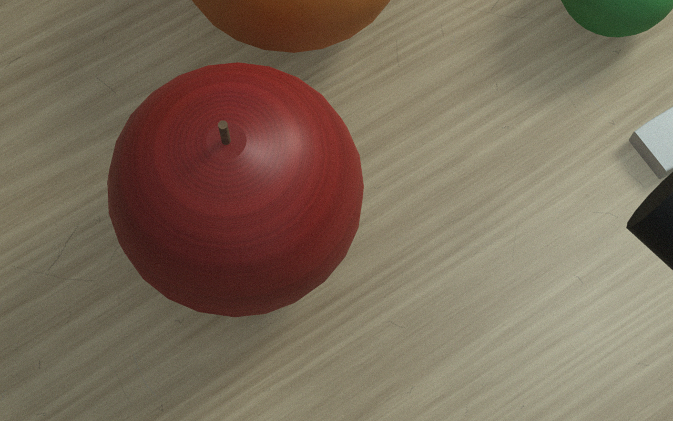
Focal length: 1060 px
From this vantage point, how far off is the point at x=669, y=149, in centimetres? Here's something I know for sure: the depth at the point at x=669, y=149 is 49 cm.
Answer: Using the given value, 49 cm.
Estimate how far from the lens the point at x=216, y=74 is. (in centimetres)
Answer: It's 41.6 cm away.
